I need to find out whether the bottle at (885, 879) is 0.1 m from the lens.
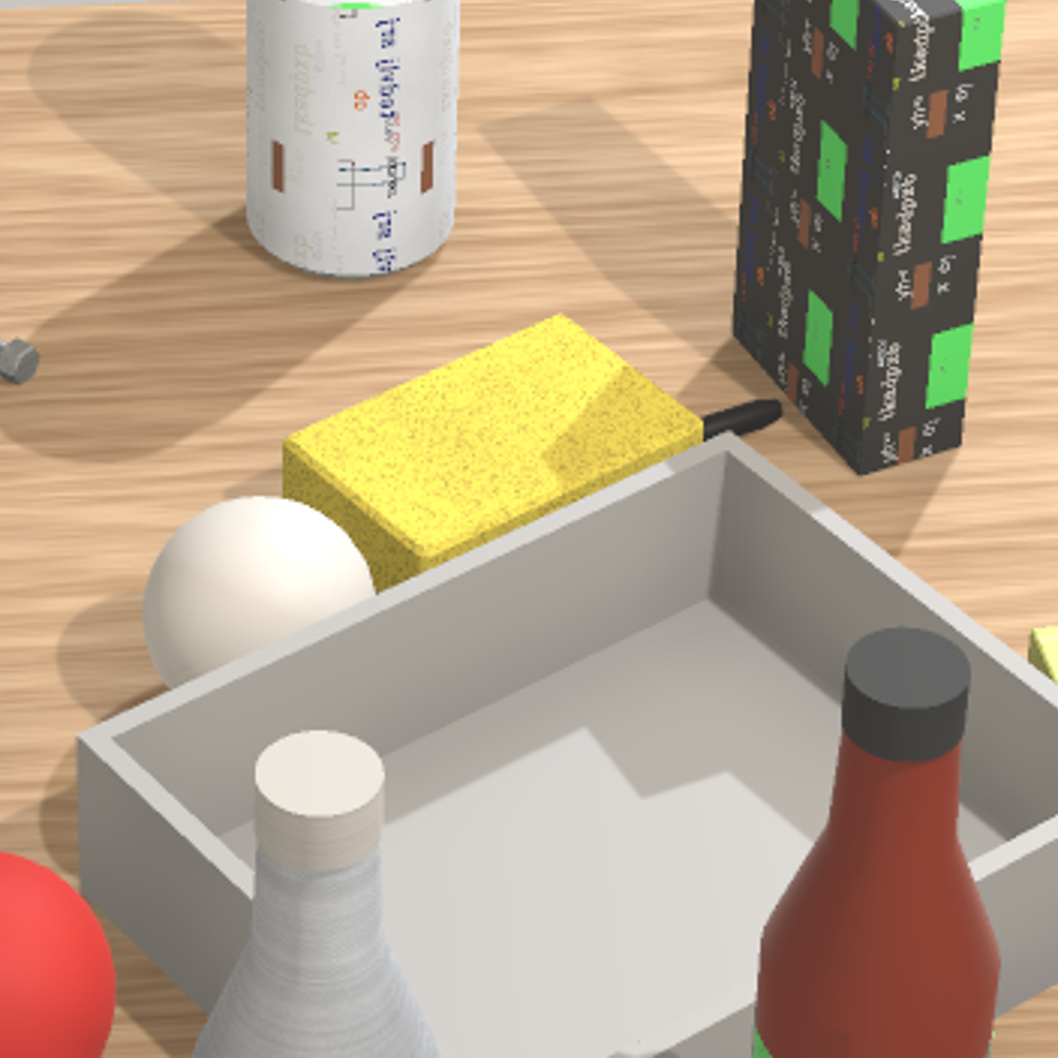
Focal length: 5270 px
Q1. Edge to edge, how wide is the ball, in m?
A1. 0.06 m

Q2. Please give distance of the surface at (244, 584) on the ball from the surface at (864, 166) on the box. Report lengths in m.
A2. 0.24 m

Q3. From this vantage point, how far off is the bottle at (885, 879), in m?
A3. 1.28 m

